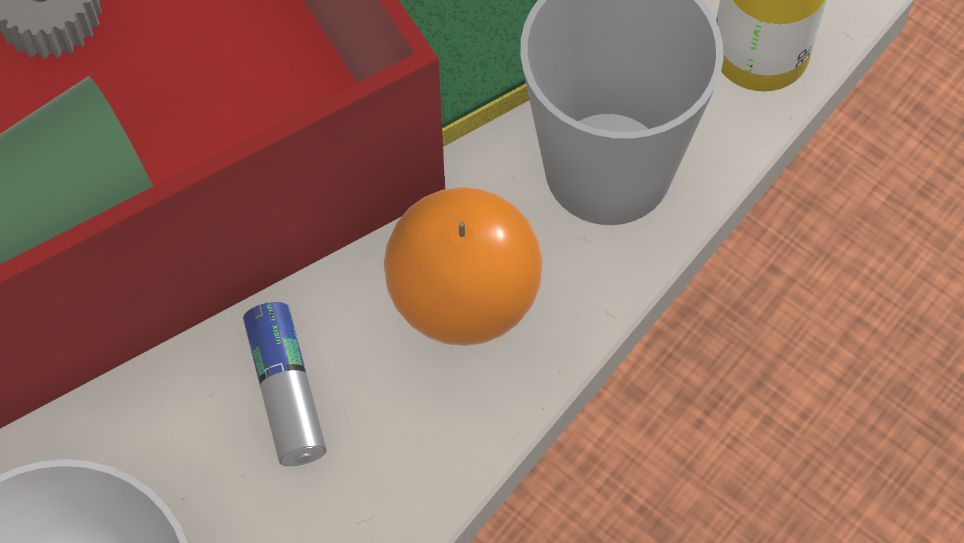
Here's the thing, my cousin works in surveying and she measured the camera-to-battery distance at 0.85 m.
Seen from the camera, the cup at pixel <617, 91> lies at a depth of 0.91 m.
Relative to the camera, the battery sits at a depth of 0.85 m.
